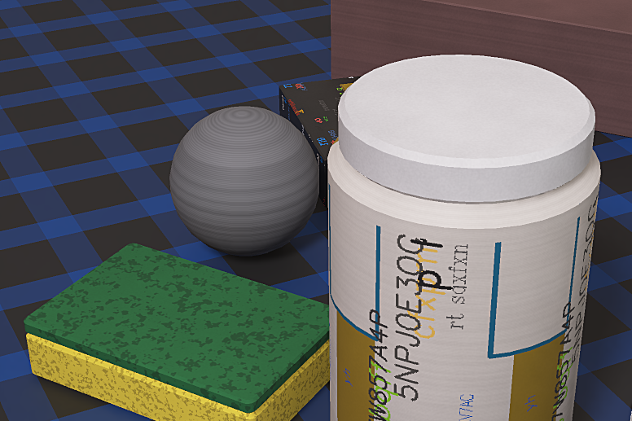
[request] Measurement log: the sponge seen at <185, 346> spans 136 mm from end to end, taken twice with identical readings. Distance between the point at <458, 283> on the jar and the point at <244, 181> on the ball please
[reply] 228 mm
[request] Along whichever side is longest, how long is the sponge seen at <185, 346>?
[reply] 136 mm
